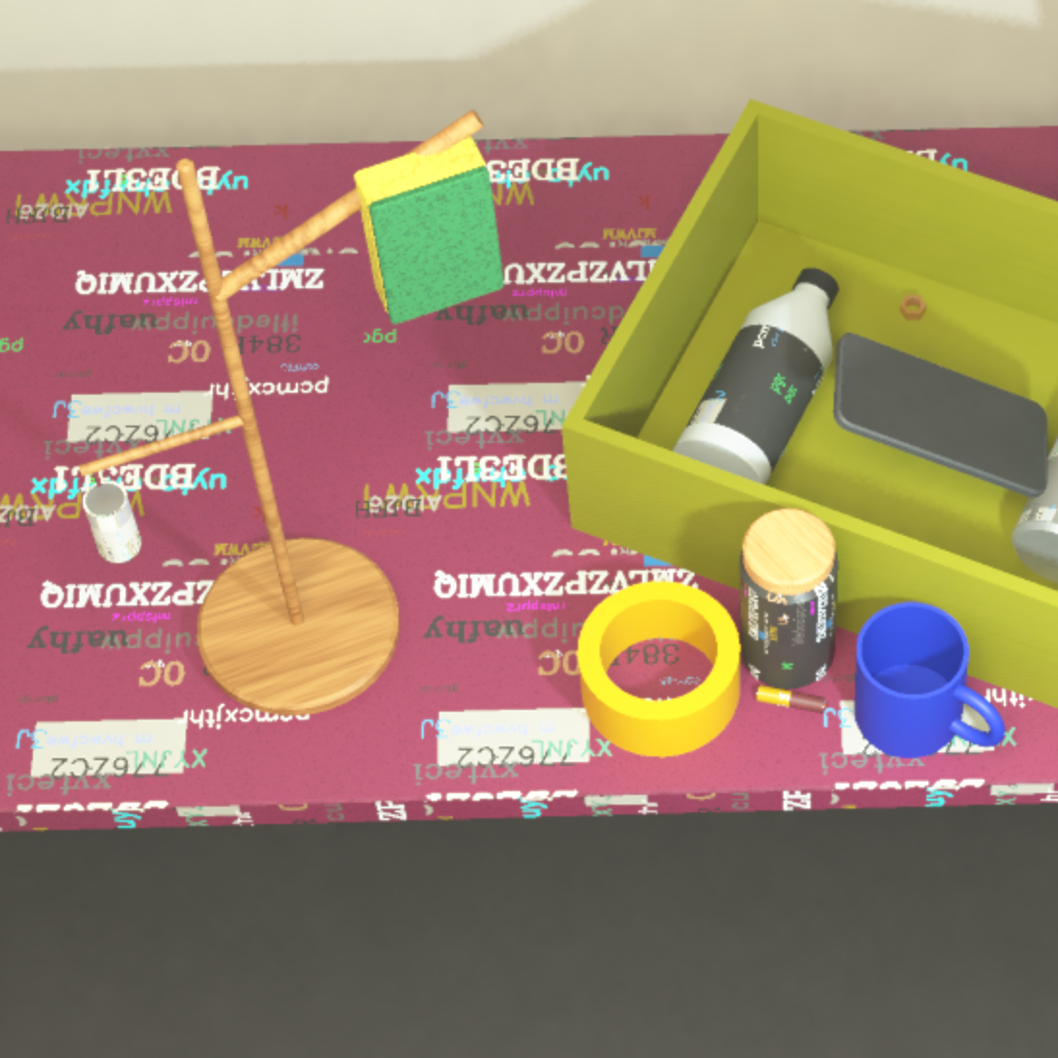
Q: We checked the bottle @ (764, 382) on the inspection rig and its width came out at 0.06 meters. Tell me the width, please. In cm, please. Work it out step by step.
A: True size = 6.0 cm (your figure)
No estimate is needed, so the answer is 6.0 cm.
